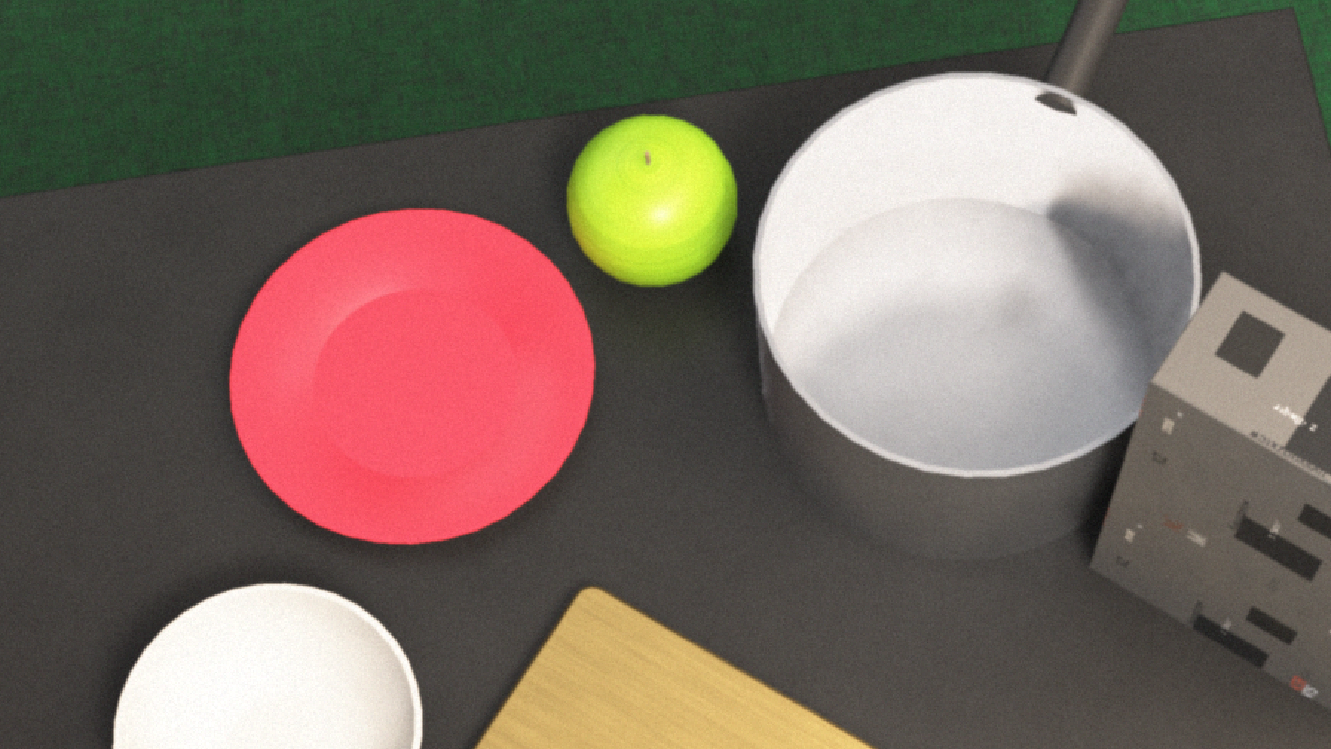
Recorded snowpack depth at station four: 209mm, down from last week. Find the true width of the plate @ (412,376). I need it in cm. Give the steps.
Depth ≈ 126.6 cm
Edges: (230, 376), (591, 376)
Size in the image = 591 - 230 = 361 px
Focal length ≈ 2610 px
Physical size = depth * size in the image / focal length = 126.6 * 361 / 2610 = 17.5 cm
